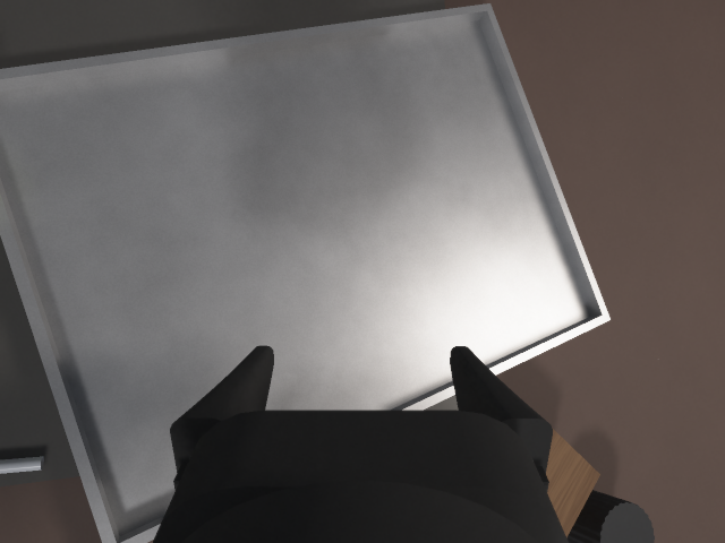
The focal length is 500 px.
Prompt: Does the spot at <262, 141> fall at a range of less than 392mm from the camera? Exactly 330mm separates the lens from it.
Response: Yes.

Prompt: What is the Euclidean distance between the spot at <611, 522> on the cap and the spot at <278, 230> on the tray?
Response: It comes to 293mm.

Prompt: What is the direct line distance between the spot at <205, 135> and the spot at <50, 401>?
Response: I get 177mm.

